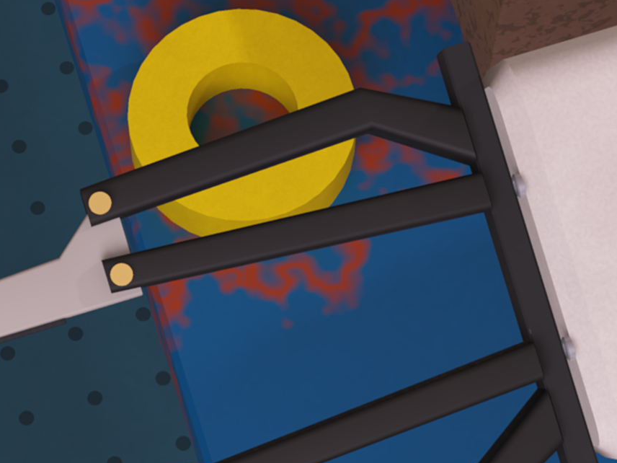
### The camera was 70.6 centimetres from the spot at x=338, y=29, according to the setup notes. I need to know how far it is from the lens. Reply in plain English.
From what you told me, 70.6 centimetres.

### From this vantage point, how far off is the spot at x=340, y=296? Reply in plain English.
68.3 centimetres from the camera.

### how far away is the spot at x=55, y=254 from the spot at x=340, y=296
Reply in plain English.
Straight line: 79.9 centimetres.

